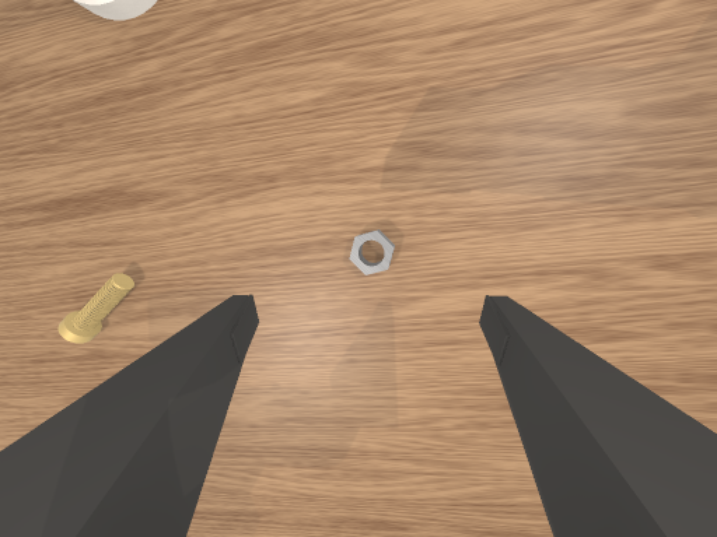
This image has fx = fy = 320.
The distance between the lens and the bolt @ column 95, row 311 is 24 cm.
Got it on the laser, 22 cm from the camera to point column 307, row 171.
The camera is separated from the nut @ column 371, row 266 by 21 cm.
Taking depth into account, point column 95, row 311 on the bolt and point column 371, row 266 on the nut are 22 cm apart.
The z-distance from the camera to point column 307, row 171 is 22 cm.
